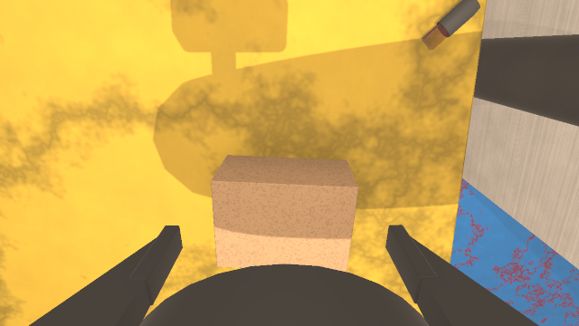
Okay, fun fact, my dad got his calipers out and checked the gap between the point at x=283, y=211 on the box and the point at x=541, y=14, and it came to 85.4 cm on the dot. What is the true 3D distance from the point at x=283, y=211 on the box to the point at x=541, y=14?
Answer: 85.4 cm
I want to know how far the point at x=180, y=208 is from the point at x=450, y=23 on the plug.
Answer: About 36.7 cm
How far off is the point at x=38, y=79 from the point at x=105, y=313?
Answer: About 34.7 cm
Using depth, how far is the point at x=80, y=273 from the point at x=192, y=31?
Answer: About 38.1 cm
